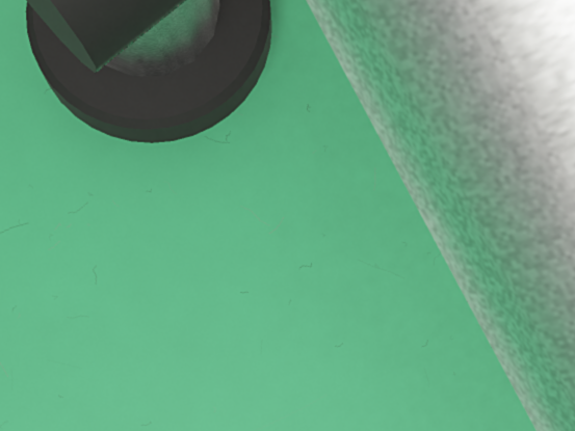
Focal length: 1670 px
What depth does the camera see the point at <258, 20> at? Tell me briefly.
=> Around 814 mm.
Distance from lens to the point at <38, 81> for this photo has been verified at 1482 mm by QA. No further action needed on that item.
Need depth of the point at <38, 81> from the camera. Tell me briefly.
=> From what you told me, 1482 mm.
